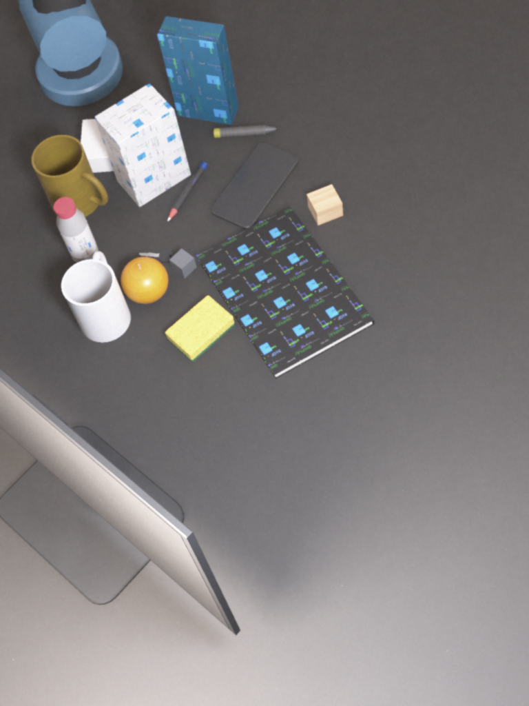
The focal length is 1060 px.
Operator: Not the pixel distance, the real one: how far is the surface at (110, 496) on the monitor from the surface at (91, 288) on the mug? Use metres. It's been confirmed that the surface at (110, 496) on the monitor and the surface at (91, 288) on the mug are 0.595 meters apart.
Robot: 0.595
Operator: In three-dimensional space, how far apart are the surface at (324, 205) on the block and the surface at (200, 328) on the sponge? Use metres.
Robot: 0.301
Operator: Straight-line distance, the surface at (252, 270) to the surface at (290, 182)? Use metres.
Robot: 0.197
